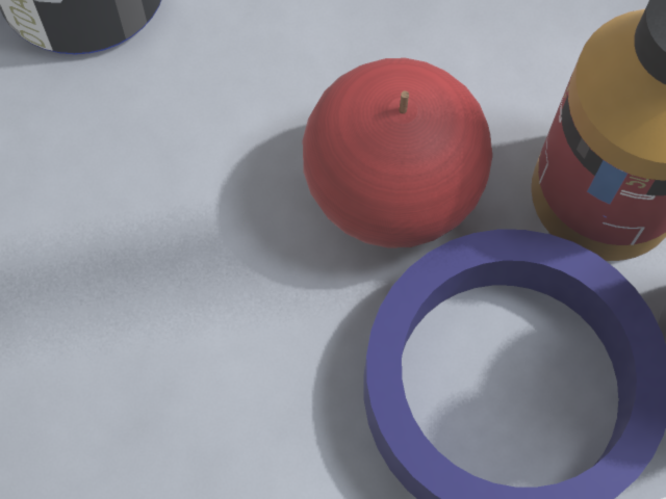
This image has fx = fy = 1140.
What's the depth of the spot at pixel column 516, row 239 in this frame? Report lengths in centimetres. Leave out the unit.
38.6

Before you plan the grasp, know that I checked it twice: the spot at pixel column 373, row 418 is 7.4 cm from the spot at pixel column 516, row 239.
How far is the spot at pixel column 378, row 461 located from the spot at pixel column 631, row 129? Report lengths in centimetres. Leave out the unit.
12.9

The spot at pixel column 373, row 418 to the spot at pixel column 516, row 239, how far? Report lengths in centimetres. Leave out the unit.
7.4

